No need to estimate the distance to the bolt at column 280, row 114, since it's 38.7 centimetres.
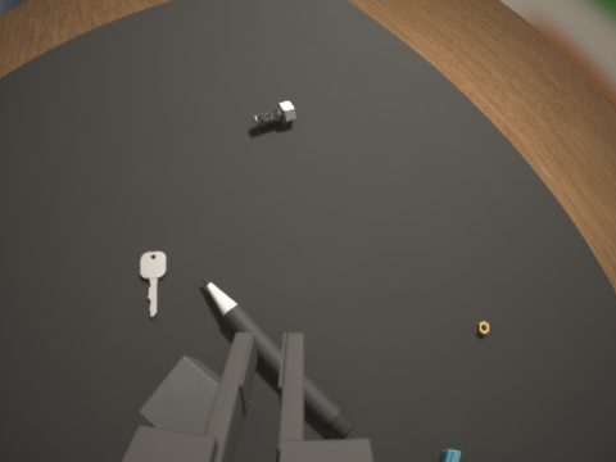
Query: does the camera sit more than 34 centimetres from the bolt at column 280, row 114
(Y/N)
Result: Y
